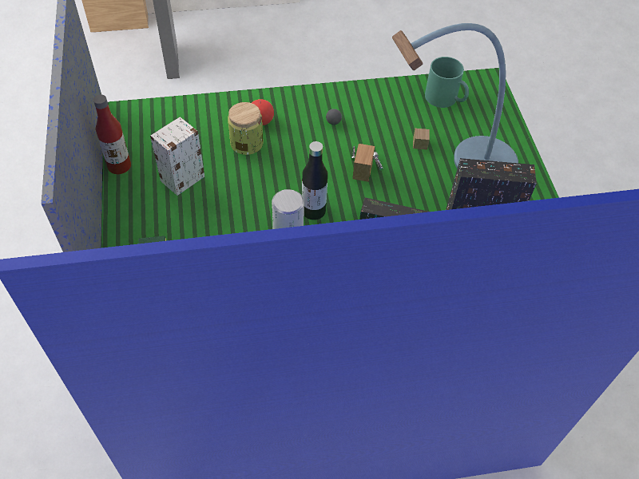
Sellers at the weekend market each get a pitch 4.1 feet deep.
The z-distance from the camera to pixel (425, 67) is 10.6 feet.
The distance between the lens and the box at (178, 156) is 5.6 feet.
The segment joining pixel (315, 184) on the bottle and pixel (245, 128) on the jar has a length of 0.9 feet.
